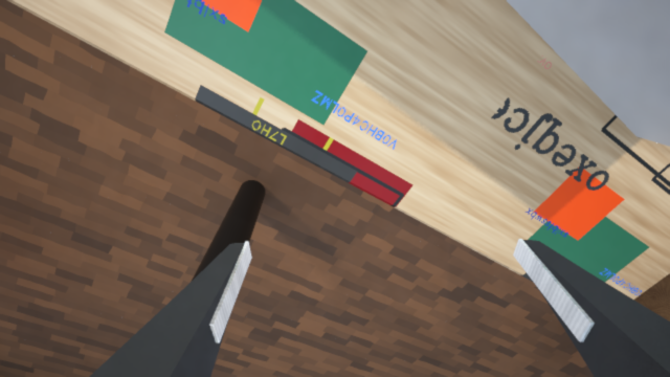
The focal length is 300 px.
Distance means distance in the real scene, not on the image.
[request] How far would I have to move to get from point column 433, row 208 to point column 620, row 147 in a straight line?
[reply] Approximately 11.7cm.
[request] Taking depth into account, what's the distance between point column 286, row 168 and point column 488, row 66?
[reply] Approximately 90.1cm.
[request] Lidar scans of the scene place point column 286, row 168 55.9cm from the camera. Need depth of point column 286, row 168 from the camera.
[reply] 55.9cm.
